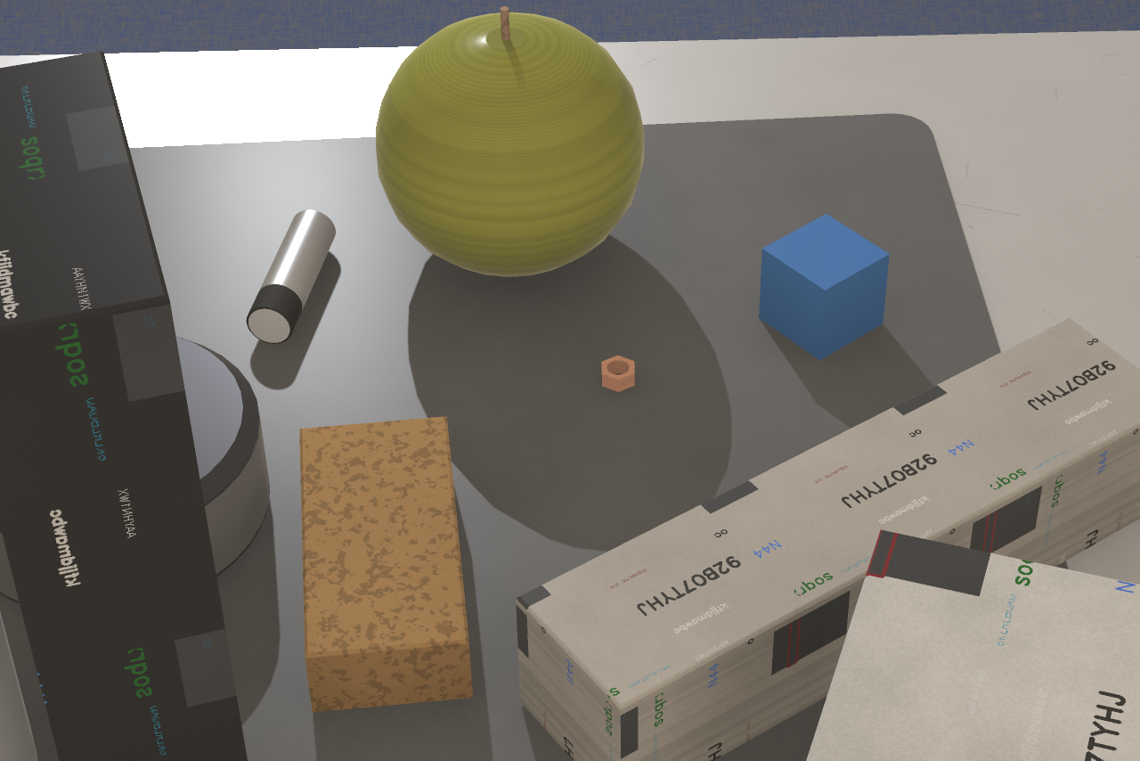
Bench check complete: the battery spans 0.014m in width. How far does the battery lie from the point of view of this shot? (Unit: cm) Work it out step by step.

Physical size ~ 1.4 cm (given)
Edge pixels: (270, 267), (312, 286)
Apparent size = sqrt((312 - 270)**2 + (286 - 267)**2) = 46 px
Focal length ~ 2260 px
Depth = focal length * physical size / apparent size = 2260 * 1.4 / 46 = 68.8 cm
